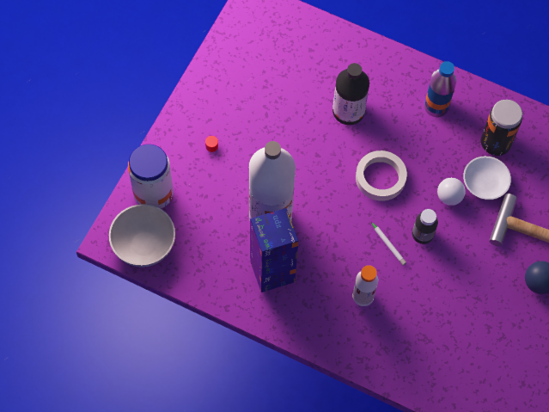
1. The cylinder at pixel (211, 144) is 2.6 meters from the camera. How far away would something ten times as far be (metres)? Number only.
26
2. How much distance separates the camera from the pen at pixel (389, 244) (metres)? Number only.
2.53
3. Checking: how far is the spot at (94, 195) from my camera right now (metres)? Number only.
3.6
